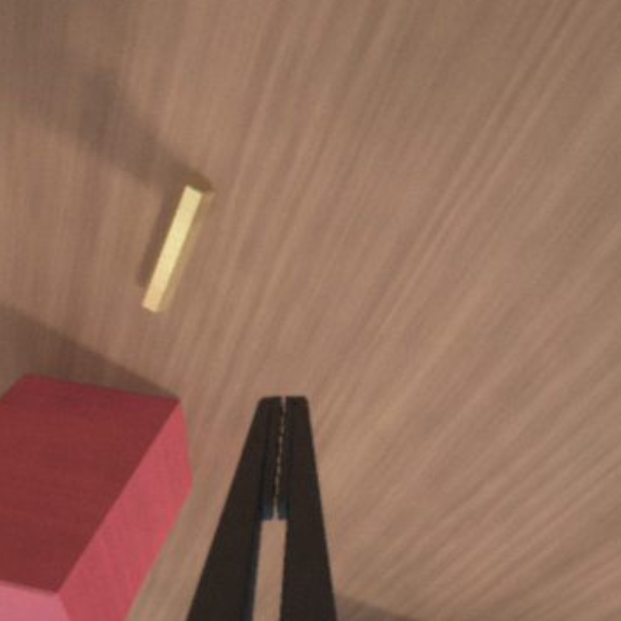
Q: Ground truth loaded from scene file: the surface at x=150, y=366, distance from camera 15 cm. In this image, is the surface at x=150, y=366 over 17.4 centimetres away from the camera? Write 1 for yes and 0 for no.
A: 0
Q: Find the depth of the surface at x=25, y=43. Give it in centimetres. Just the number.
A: 10.9
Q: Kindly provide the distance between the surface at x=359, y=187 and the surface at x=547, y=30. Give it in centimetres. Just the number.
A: 4.3
